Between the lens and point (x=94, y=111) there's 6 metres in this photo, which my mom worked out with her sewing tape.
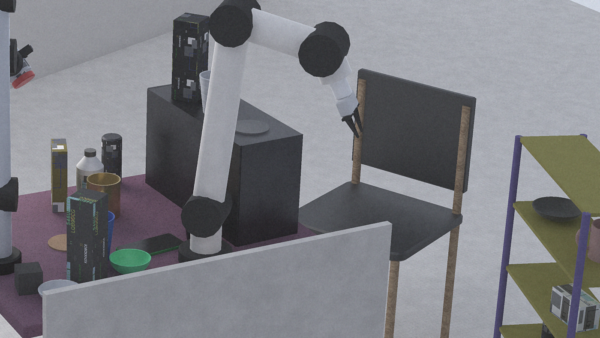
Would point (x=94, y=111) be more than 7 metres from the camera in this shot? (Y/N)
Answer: N
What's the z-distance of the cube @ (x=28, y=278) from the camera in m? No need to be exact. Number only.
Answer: 3.1
